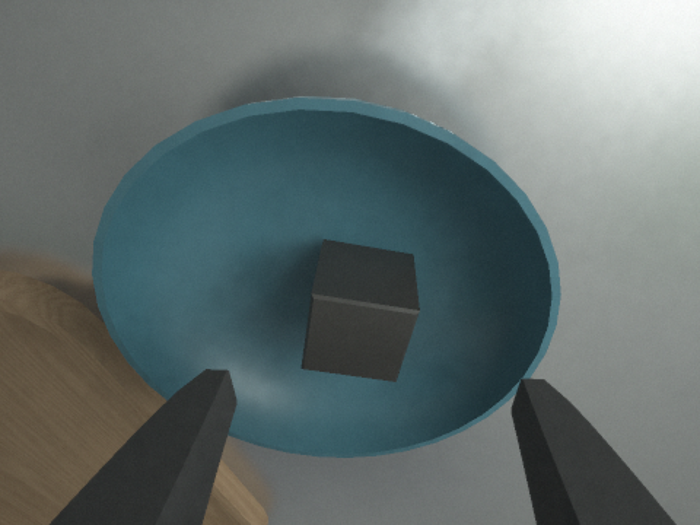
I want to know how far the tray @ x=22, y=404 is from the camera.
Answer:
Approximately 26 cm
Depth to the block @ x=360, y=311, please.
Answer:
Approximately 15.2 cm
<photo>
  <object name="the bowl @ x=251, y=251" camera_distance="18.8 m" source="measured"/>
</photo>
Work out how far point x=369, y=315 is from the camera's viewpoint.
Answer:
Approximately 15.3 cm
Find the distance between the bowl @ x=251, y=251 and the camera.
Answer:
That 18.8 m doesn't fit this picture. I'd estimate 18.8 cm.
